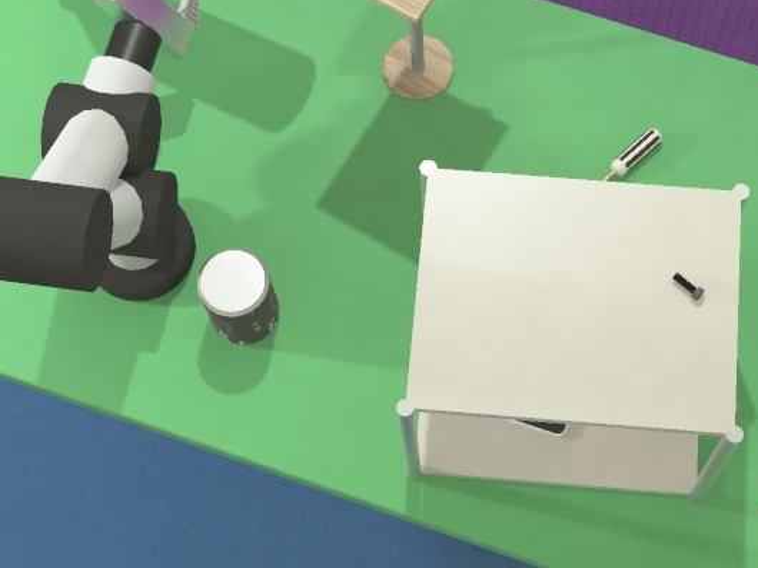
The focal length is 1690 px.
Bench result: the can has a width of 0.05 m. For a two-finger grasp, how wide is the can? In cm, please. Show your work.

Physical span: about 5.0 cm (given)
So the width is 5.0 cm.
